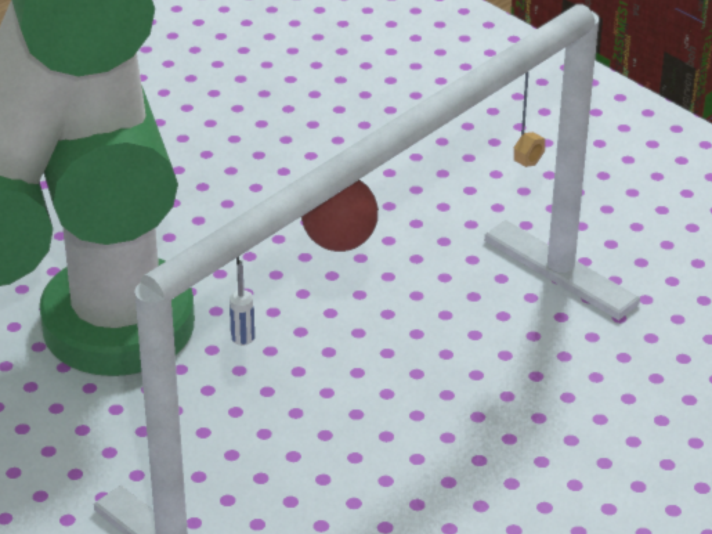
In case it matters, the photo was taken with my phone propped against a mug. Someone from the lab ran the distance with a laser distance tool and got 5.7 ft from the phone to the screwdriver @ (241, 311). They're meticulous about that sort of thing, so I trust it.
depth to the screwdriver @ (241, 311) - 5.7 ft
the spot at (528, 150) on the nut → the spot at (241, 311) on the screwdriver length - 1.2 ft
